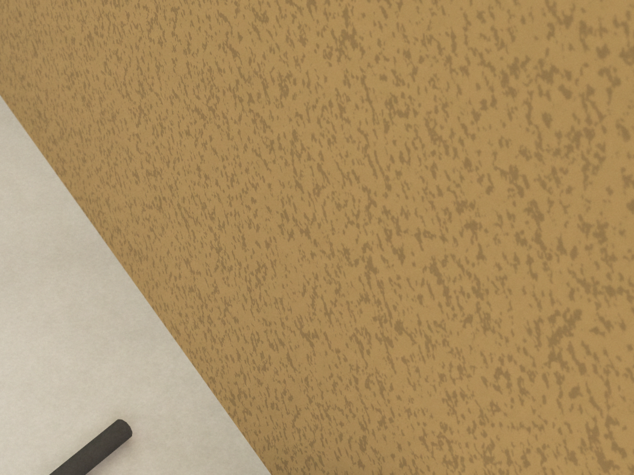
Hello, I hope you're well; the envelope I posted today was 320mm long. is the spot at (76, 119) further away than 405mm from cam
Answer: no
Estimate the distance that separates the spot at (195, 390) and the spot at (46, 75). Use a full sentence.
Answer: The spot at (195, 390) and the spot at (46, 75) are 90mm apart.
